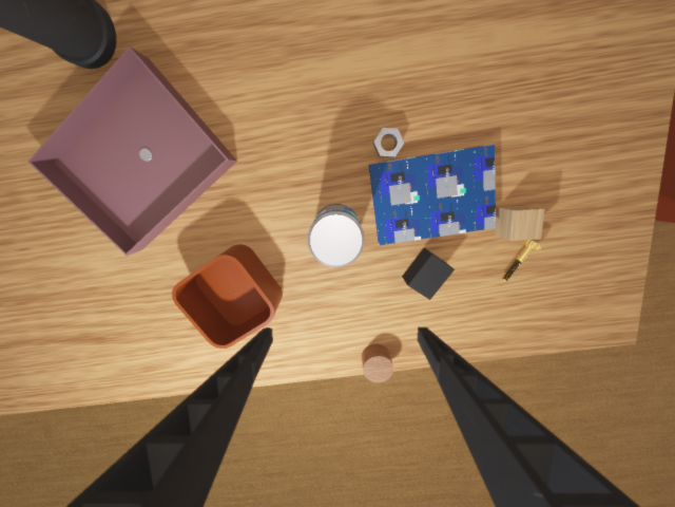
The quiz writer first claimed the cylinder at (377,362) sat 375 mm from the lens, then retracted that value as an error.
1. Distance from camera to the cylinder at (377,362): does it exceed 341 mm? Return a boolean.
True
